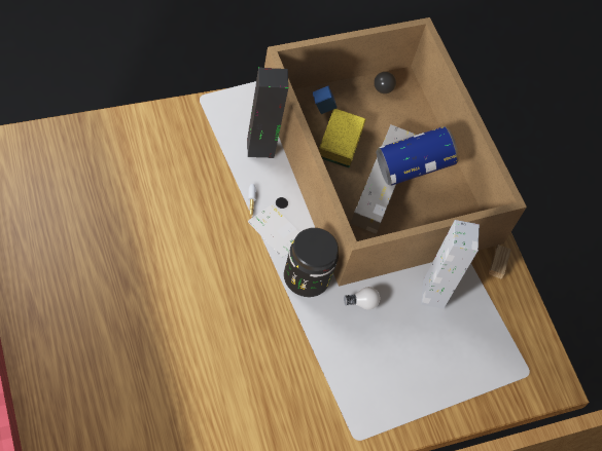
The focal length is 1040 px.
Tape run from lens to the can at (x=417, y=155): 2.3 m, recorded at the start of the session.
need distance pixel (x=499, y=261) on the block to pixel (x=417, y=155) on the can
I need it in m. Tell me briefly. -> Straight line: 0.31 m.
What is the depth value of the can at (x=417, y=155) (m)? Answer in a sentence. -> It's 2.3 m away.
